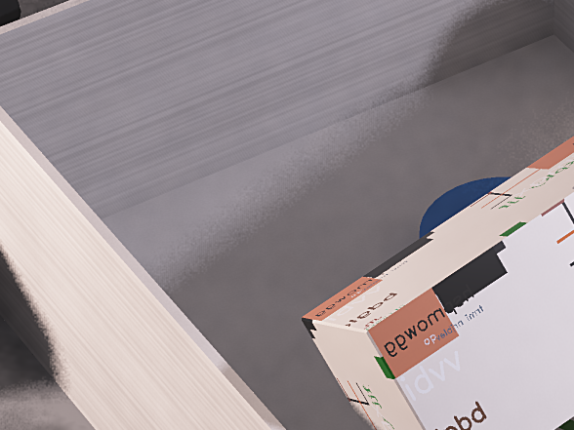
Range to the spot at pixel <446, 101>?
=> Seen from the camera, the spot at pixel <446, 101> lies at a depth of 1.8 m.
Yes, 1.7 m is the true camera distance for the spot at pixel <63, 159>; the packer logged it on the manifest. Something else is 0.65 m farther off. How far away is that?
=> That comes to 2.35 m.
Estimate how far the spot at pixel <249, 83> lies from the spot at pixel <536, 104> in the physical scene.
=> The segment joining the spot at pixel <536, 104> and the spot at pixel <249, 83> has a length of 0.13 m.
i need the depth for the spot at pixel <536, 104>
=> Along the camera's viewing axis, the spot at pixel <536, 104> is 1.78 m out.
